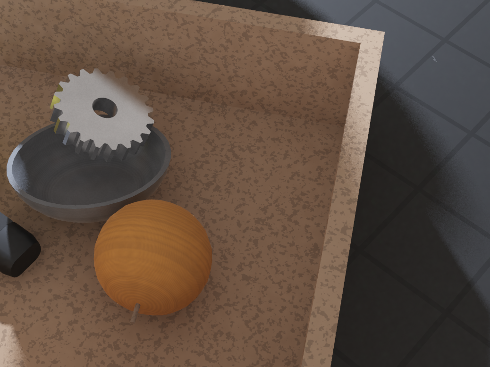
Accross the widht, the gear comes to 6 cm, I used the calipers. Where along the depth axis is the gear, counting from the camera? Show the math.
Physical span ≈ 6.0 cm, as given
Opposite edges: (54, 95), (148, 135)
Span in pixels = sqrt((148 - 54)^2 + (135 - 95)^2) = 102 px
Focal length ≈ 880 px
Depth = focal length * physical span / span in pixels = 880 * 6.0 / 102 = 51.8 cm
